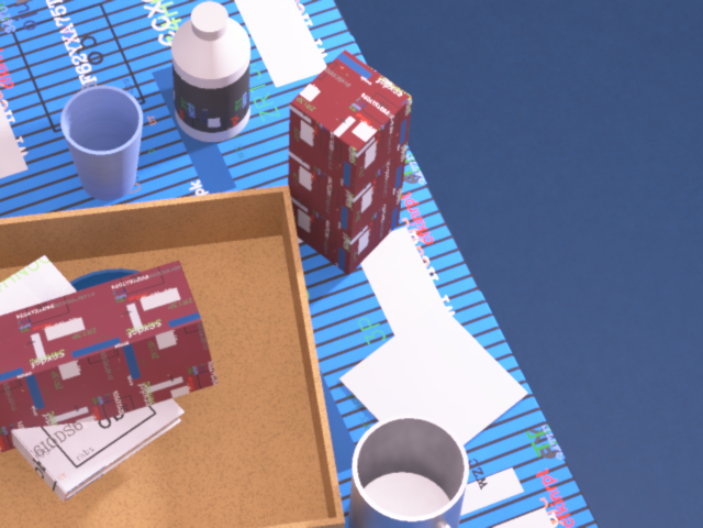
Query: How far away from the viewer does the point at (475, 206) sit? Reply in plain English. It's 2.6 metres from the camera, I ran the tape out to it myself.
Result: Using the given value, 2.6 metres.
